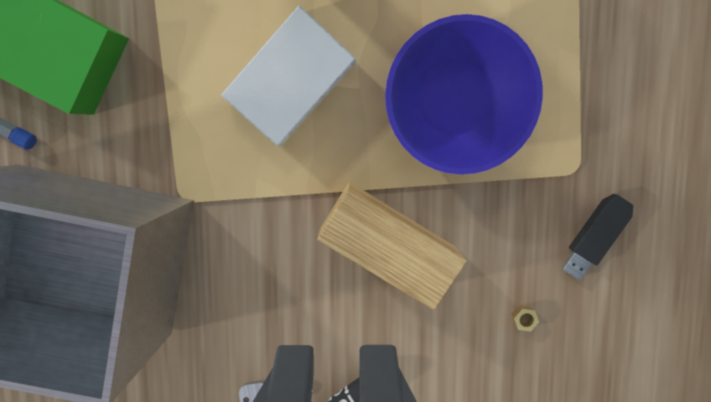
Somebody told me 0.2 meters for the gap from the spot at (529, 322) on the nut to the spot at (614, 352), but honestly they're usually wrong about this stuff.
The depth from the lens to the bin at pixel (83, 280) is 0.31 meters.
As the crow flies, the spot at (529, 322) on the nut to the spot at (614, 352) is 0.06 meters.
